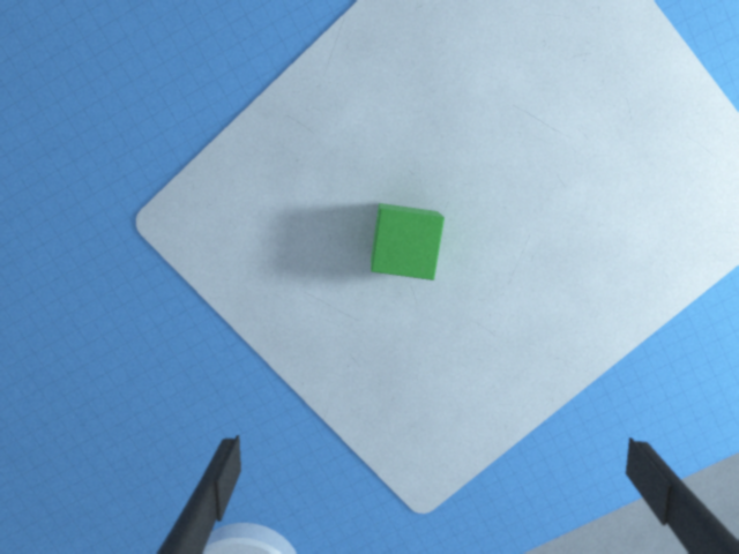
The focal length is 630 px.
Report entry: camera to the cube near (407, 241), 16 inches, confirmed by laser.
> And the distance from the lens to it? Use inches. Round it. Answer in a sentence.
The camera is 16 inches from the cube near (407, 241).
